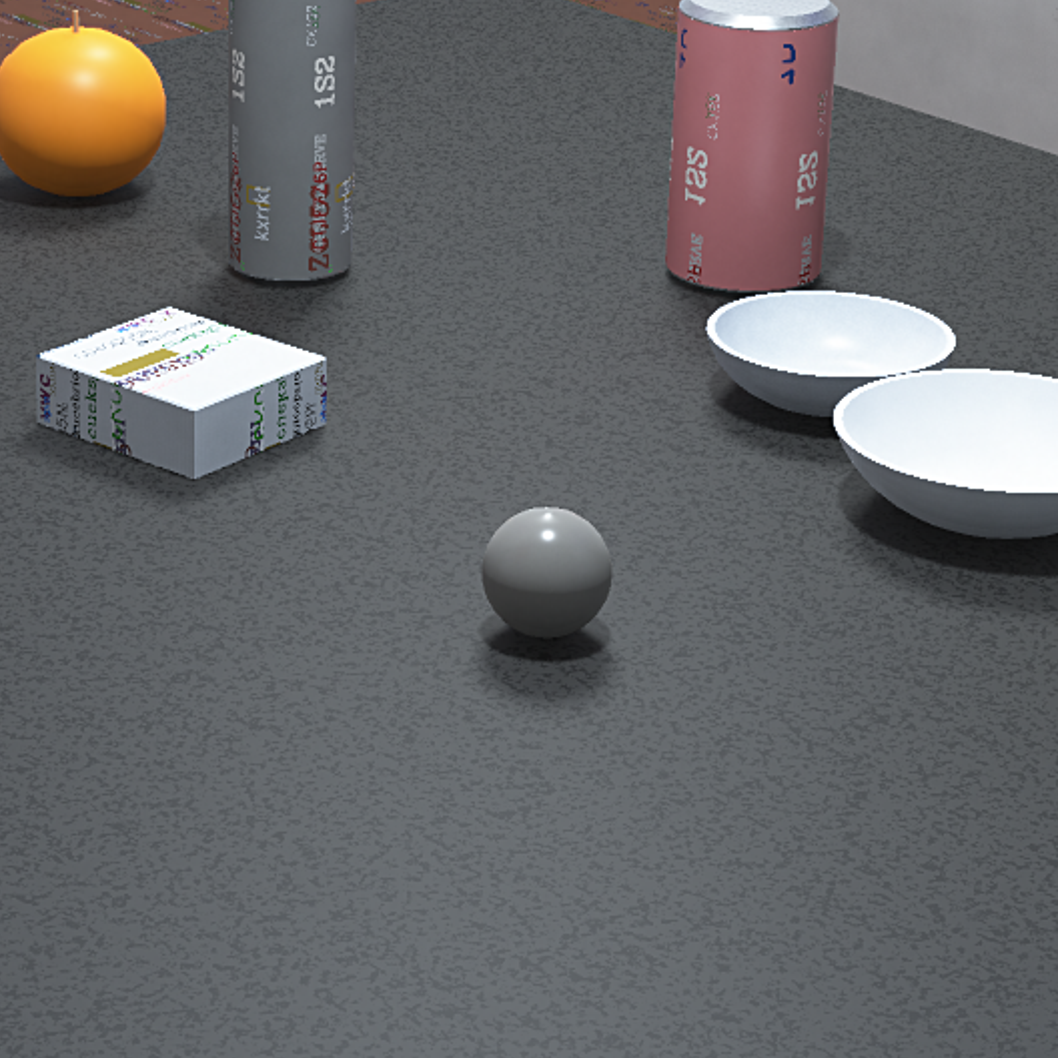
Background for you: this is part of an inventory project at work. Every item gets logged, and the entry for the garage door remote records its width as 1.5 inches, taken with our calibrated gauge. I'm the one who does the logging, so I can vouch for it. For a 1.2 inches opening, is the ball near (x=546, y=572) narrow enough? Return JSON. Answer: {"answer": false}
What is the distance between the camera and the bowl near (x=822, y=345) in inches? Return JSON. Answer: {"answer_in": 53.3}
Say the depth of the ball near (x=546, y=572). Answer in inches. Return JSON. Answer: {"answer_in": 43.1}
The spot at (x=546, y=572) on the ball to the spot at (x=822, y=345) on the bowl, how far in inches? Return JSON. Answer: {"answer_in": 11.7}
